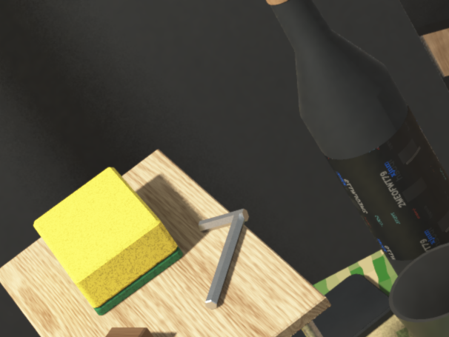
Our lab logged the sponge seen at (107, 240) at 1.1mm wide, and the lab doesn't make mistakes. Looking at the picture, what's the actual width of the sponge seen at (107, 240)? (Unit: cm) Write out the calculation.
1.1mm can't be right, so I'll go by the picture.
Depth ~ 111.1 cm
Edge pixels: (66, 270), (149, 208)
Apparent size = sqrt((149 - 66)**2 + (270 - 208)**2) = 104 px
Focal length ~ 1820 px
True size = depth * apparent size / focal length = 111.1 * 104 / 1820 = 6.3 cm
